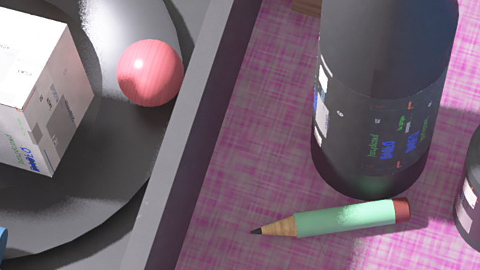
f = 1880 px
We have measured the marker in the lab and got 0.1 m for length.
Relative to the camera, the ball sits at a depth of 1.16 m.
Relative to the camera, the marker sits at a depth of 1.16 m.
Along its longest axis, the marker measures 0.1 m.
